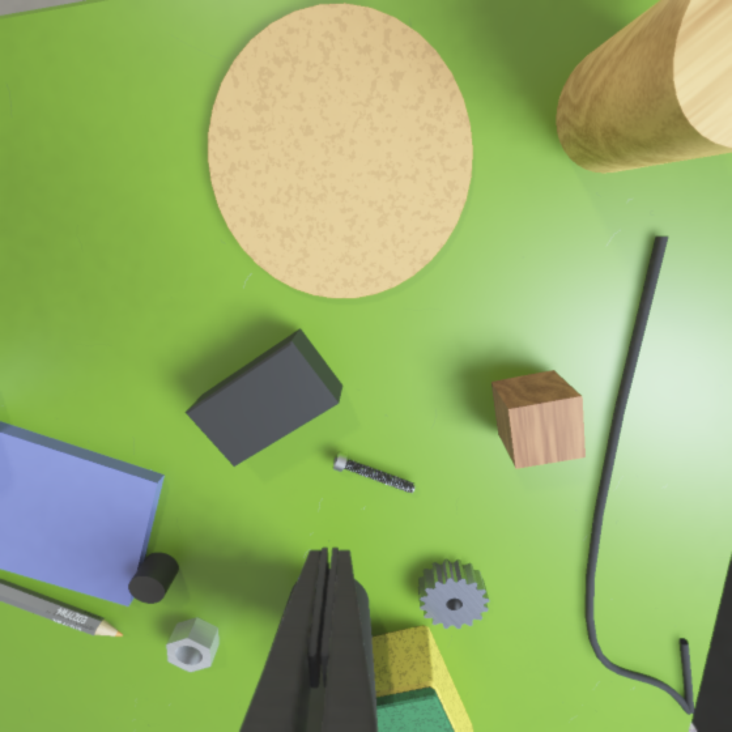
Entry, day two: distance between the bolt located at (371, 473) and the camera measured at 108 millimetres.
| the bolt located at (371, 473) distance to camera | 108 millimetres. |
